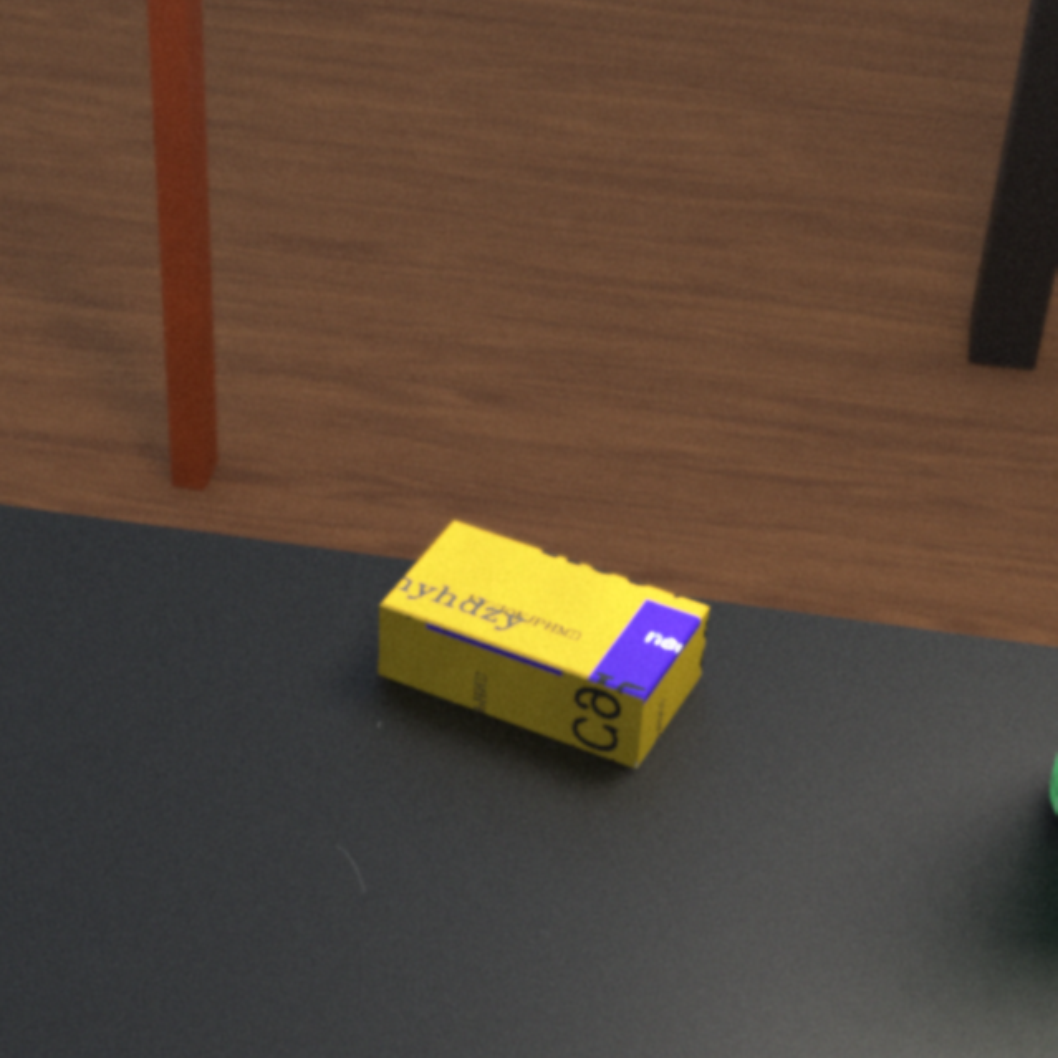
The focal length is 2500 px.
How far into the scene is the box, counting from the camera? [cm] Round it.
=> In camera coordinates, the box has a depth of 70cm.
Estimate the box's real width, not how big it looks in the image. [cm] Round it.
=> The box has a width of 5cm.
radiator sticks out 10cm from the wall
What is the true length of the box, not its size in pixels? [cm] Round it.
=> The true length of the box, not its pixel size, is 9cm.
